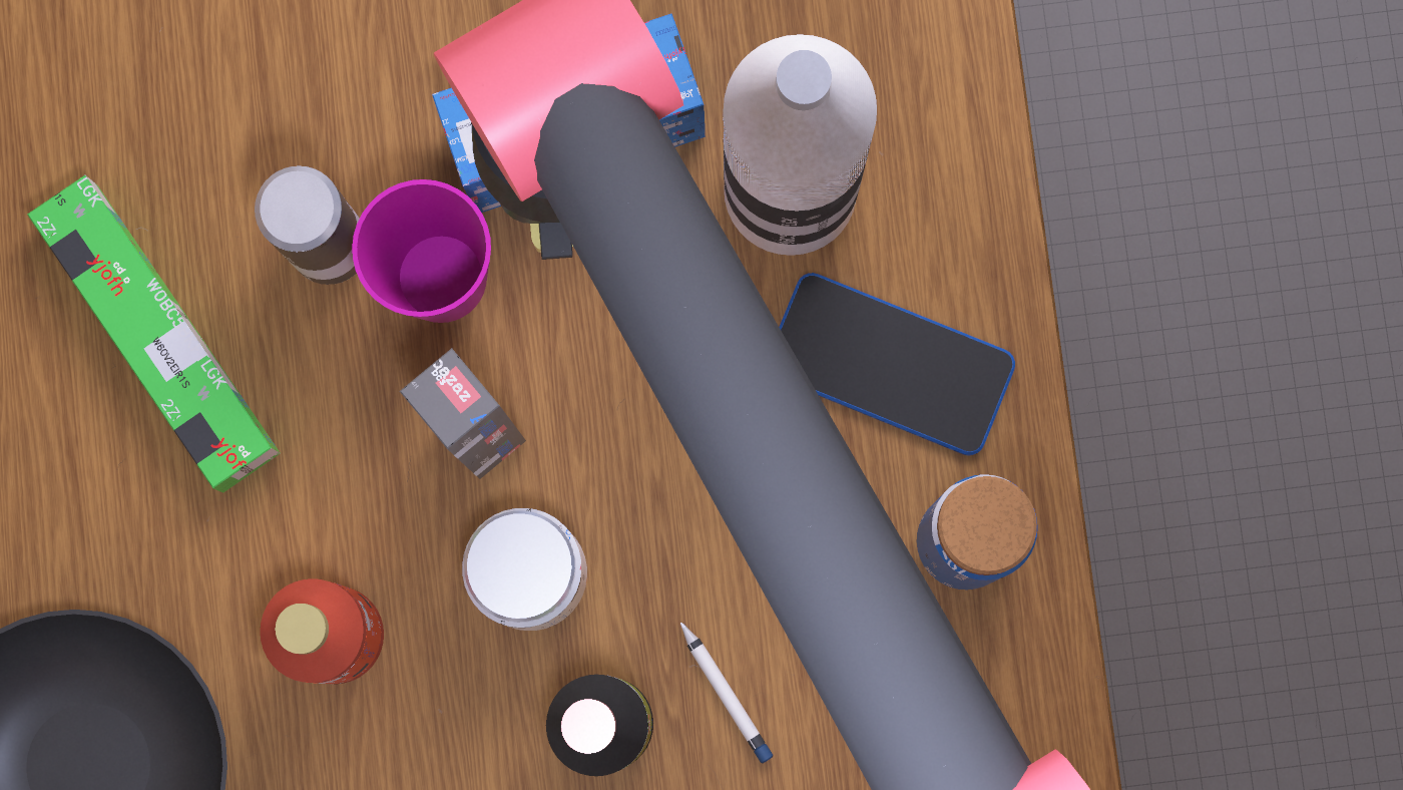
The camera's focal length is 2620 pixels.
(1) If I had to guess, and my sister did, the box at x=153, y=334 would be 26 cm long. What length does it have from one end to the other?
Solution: around 22 cm
